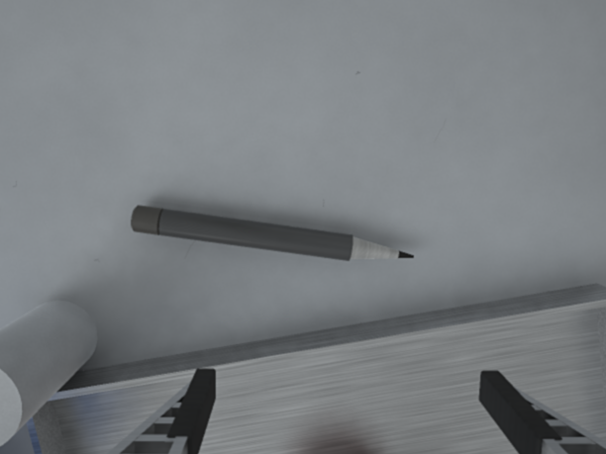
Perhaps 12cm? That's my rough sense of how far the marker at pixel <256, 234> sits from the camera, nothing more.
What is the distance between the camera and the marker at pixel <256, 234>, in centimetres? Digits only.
22.2

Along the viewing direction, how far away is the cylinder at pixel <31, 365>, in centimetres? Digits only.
18.3

